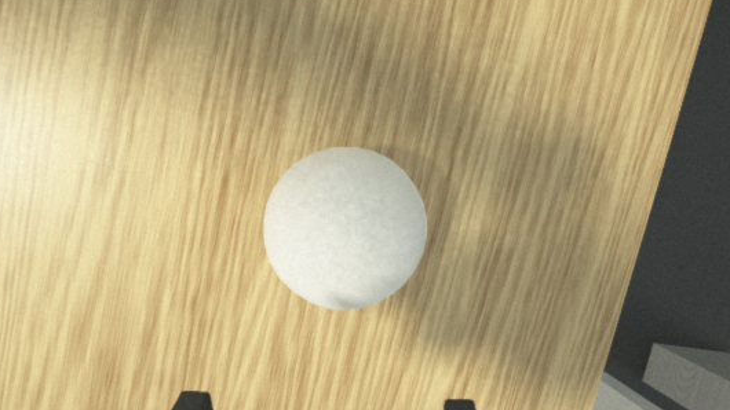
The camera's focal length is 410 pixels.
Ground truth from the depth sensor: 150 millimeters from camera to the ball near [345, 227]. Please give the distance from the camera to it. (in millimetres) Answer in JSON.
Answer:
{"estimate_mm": 150}
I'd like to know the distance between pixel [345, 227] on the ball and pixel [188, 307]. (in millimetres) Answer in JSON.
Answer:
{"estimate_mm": 112}
